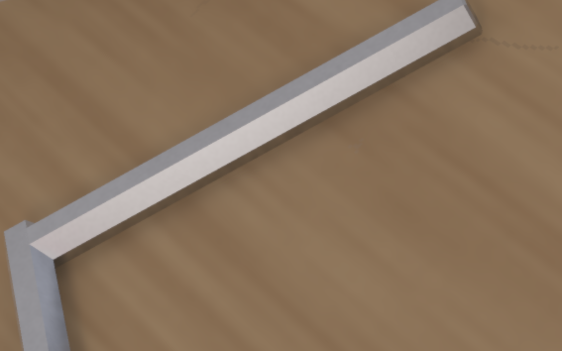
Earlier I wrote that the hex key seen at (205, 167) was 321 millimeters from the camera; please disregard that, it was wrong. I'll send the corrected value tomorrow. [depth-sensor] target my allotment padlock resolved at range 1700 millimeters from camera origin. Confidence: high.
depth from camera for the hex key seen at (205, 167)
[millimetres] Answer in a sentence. The hex key seen at (205, 167) has a depth from the camera of 370 millimeters.
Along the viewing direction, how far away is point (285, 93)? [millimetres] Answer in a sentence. The z-distance from the camera to point (285, 93) is 369 millimeters.
